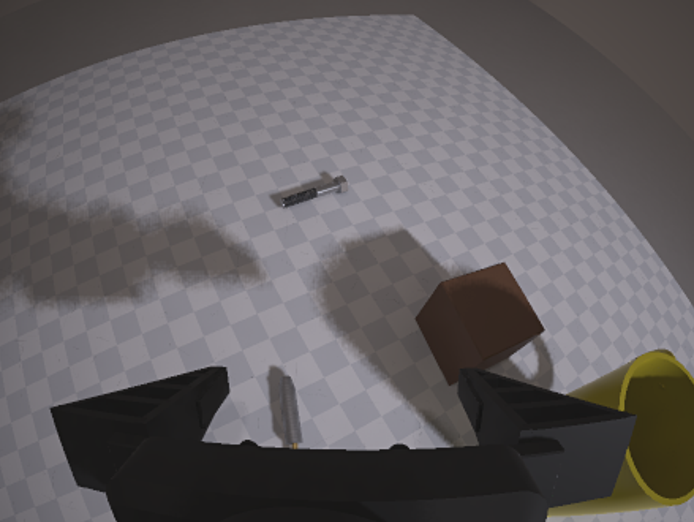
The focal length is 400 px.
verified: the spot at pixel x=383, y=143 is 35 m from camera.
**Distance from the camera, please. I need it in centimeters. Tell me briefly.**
Roughly 35 cm. The 35 m figure must have the wrong number or unit.

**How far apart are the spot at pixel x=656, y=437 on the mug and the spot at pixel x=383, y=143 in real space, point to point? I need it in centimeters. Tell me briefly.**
About 31 cm, straight-line.

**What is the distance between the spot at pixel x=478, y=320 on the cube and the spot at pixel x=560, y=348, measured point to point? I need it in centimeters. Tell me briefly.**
It comes to 10.8 cm.

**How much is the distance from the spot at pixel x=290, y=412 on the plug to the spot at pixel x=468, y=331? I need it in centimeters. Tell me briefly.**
Straight line: 10.5 cm.

